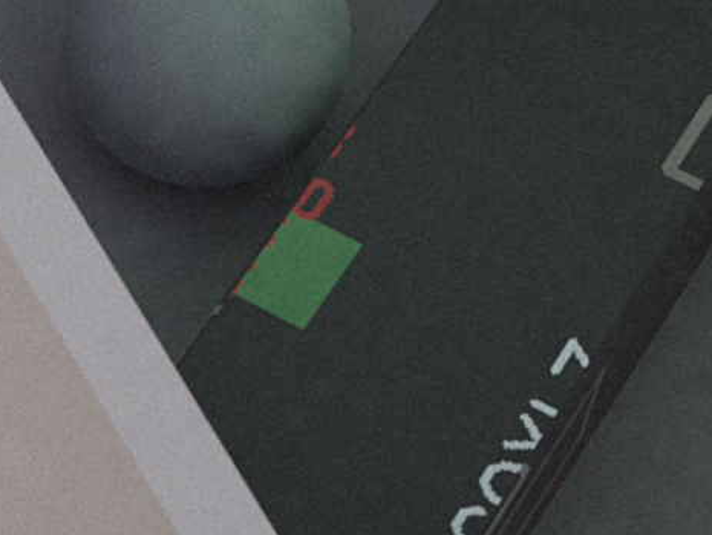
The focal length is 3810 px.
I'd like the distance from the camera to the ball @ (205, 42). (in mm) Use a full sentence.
Seen from the camera, the ball @ (205, 42) lies at a depth of 503 mm.
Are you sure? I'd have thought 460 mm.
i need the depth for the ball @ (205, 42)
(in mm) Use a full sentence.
Relative to the camera, the ball @ (205, 42) sits at a depth of 503 mm.
